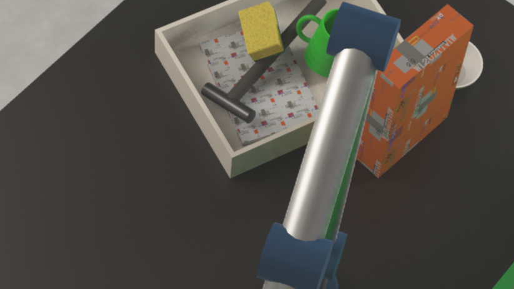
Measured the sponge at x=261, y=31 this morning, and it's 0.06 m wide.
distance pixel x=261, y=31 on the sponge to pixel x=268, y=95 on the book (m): 0.11
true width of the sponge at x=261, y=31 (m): 0.06
